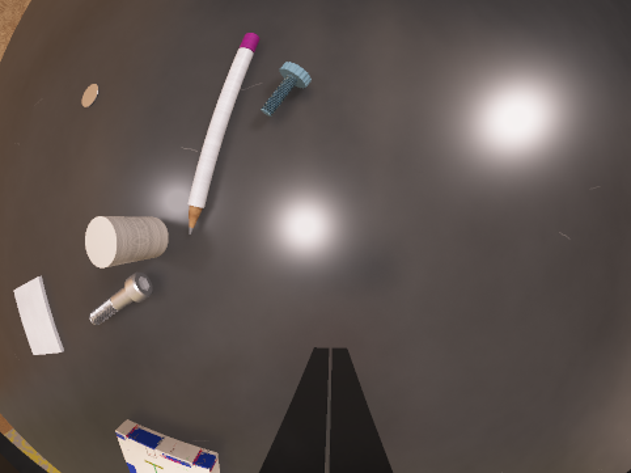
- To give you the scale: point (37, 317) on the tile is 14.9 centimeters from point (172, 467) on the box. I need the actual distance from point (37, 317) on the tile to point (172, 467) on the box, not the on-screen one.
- 14.9 centimeters
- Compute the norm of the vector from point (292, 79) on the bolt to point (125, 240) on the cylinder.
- 9.5 centimeters
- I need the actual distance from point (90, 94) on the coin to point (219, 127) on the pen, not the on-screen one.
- 11.1 centimeters
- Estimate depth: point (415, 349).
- 12 centimeters
